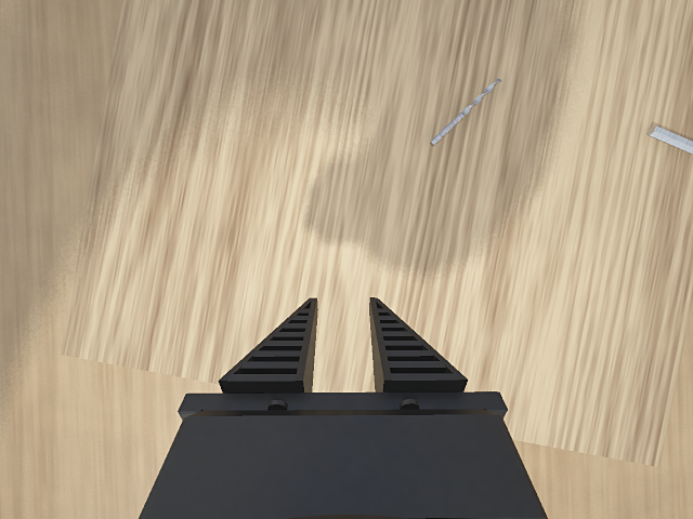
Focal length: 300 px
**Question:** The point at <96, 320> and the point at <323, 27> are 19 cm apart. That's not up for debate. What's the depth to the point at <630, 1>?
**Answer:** That's 15.1 cm.

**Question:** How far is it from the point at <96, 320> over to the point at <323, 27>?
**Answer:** Straight line: 19 cm.

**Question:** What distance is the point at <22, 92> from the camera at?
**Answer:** 15.5 cm from the camera.

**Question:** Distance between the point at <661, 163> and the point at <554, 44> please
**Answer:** 8.1 cm

